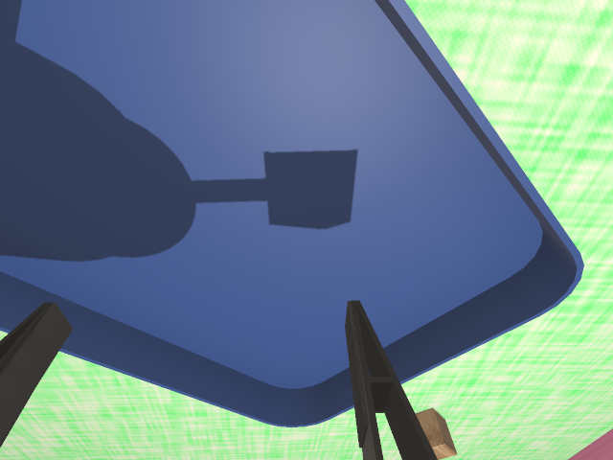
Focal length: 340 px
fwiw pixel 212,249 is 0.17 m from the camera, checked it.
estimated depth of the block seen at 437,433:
0.28 m
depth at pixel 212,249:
0.17 m
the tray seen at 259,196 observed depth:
0.15 m
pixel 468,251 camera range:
0.18 m
